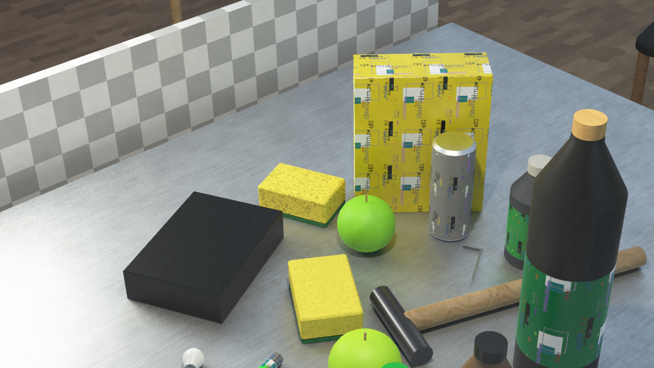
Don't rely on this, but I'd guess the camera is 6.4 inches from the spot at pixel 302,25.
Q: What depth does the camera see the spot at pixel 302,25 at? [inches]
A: 64.8
